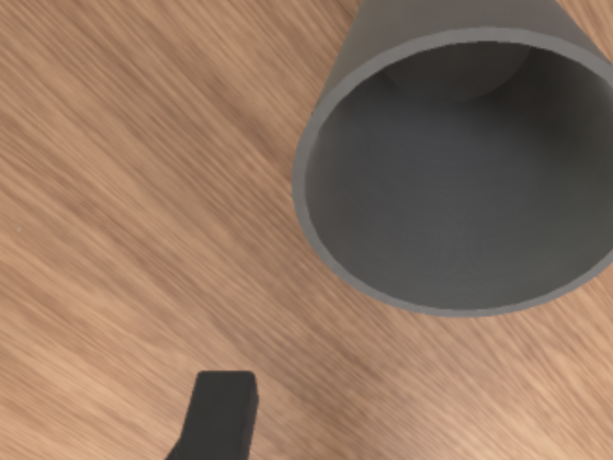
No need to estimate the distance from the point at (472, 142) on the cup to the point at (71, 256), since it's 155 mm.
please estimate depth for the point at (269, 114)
235 mm

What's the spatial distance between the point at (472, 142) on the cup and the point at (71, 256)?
155 mm

